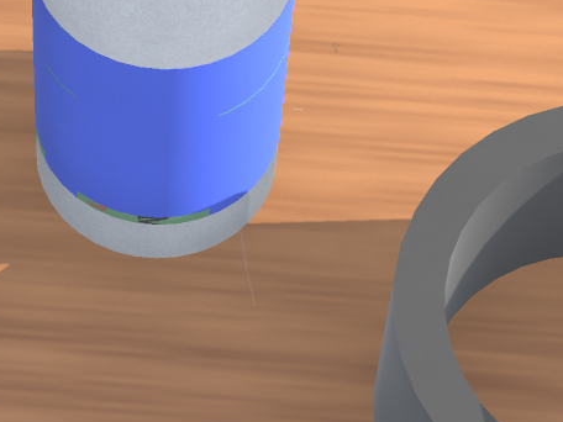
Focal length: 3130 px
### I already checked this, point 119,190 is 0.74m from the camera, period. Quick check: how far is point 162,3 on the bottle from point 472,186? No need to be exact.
0.09m

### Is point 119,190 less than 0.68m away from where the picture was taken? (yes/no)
No

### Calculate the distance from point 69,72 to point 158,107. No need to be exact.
0.02m

